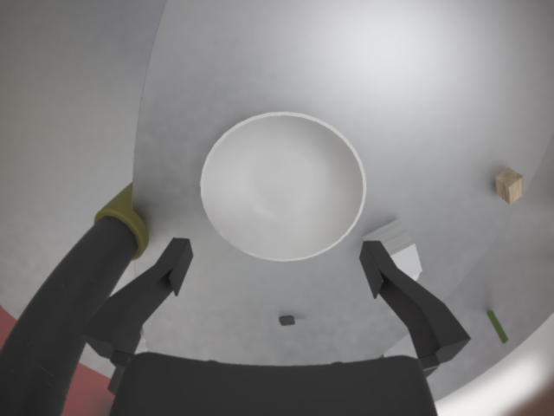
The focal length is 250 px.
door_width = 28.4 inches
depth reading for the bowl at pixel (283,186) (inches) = 10.5
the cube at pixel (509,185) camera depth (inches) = 8.6
